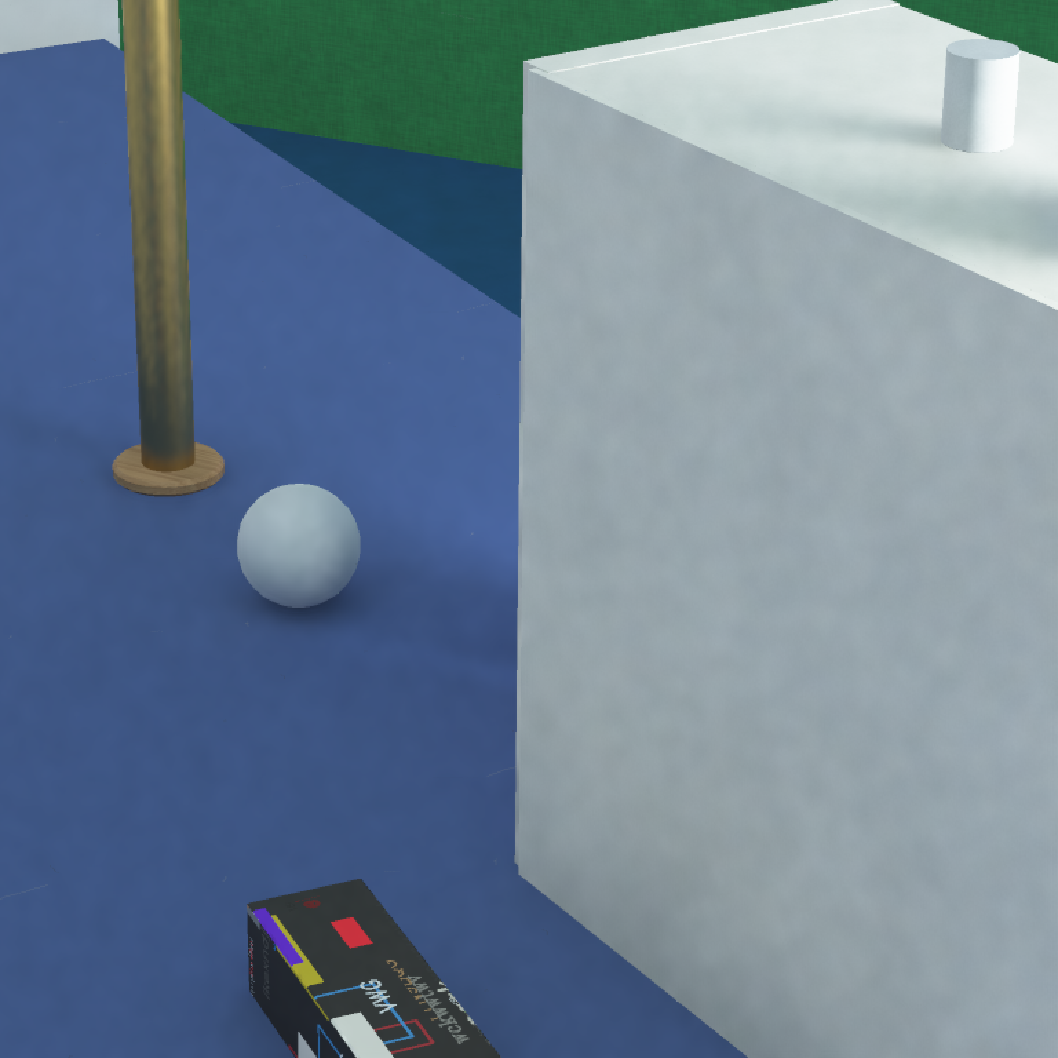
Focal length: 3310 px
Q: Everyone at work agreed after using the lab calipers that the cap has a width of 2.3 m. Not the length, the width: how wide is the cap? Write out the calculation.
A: 2.3 m can't be right, so I'll go by the picture.
Depth ≈ 107.7 cm
Edge pixels: (943, 93), (1016, 98)
Size in the image = √((1016 − 943)² + (98 − 93)²) = 73 px
Real size = depth × size in the image ÷ focal length = 107.7 × 73 ÷ 3310 = 2.4 cm
